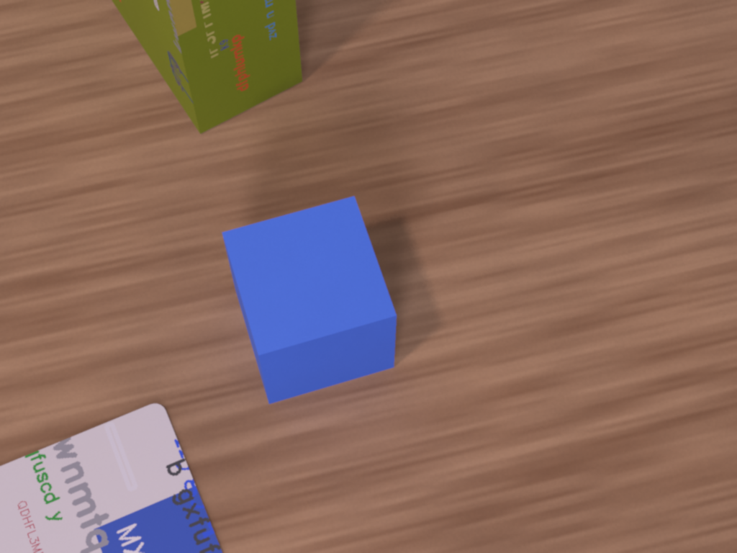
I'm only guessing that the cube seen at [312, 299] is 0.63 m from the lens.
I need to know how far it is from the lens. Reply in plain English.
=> In camera coordinates, the cube seen at [312, 299] has a depth of 0.303 m.
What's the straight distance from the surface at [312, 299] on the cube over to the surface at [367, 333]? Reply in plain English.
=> The surface at [312, 299] on the cube and the surface at [367, 333] are 0.016 m apart.
